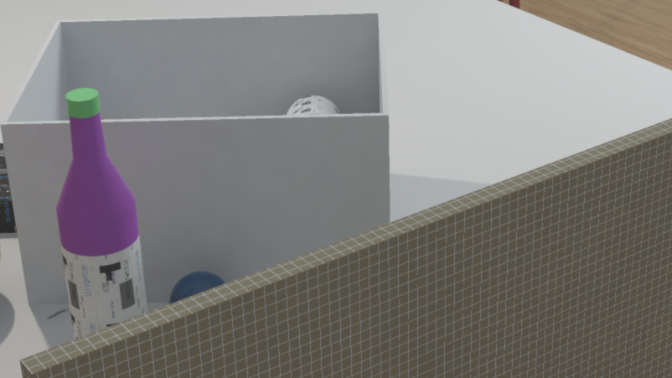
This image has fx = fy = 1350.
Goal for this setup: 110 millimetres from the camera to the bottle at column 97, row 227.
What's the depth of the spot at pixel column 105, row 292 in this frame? ~1294 millimetres
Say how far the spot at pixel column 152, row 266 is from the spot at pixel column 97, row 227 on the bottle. ~204 millimetres
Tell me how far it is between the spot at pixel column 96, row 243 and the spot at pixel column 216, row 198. ~184 millimetres
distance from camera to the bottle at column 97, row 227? ~1261 millimetres
